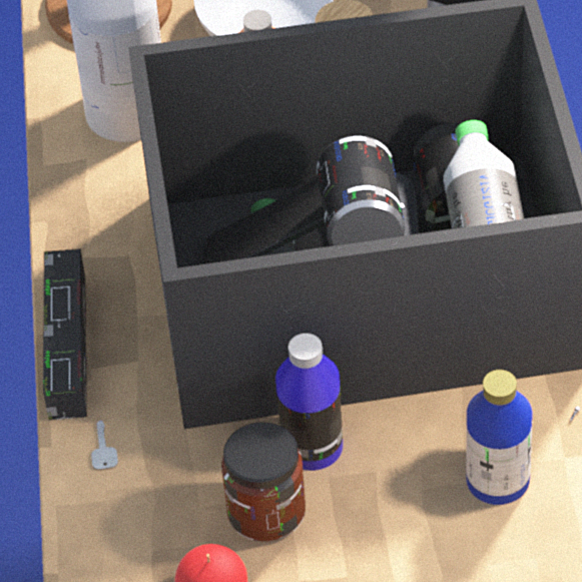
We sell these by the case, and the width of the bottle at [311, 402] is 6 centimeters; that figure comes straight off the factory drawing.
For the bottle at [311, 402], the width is 6 centimeters.
